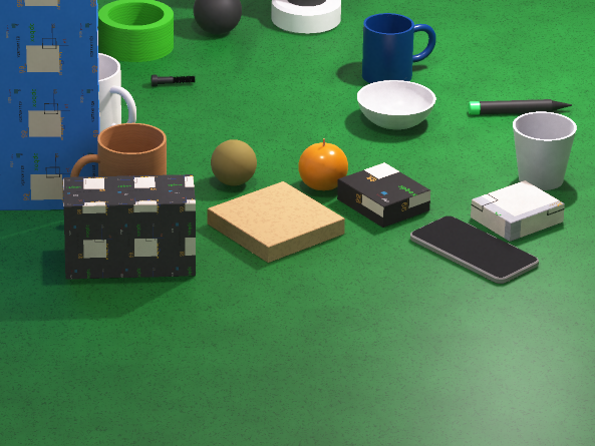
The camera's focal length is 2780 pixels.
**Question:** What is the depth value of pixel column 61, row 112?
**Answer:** The z-distance from the camera to pixel column 61, row 112 is 10.8 feet.

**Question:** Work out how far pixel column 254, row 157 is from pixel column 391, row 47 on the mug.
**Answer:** Taking depth into account, pixel column 391, row 47 on the mug and pixel column 254, row 157 are 1.1 feet apart.

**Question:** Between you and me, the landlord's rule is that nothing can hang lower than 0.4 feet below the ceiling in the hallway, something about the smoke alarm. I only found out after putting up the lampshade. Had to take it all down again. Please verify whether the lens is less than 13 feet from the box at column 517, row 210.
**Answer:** Yes.

